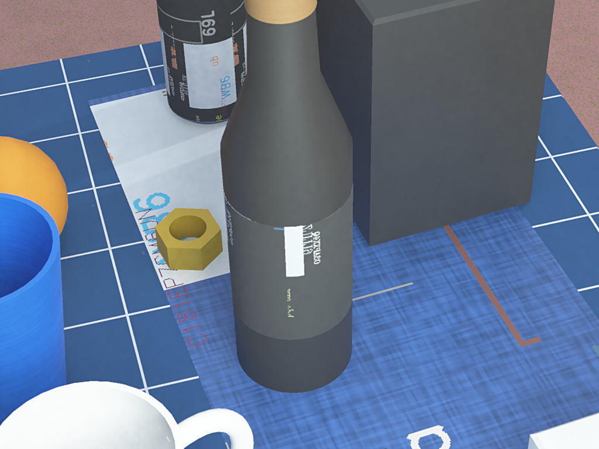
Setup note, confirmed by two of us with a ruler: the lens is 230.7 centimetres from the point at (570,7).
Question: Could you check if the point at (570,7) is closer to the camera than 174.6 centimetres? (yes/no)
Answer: No

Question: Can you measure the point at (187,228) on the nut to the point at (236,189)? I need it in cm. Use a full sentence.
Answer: Measured point to point, the point at (187,228) on the nut and the point at (236,189) are 16.5 centimetres apart.

